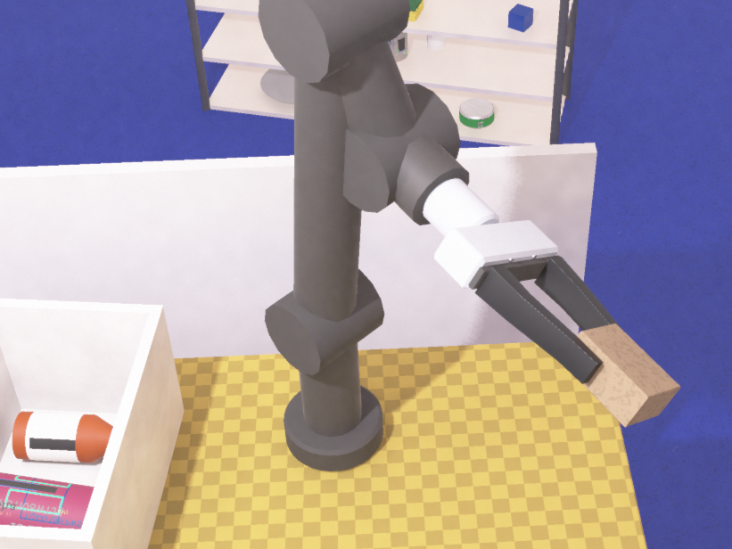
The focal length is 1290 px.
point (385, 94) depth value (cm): 107.4
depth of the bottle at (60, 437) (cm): 141
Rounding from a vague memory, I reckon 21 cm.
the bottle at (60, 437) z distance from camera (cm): 141
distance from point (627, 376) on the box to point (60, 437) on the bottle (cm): 68.8
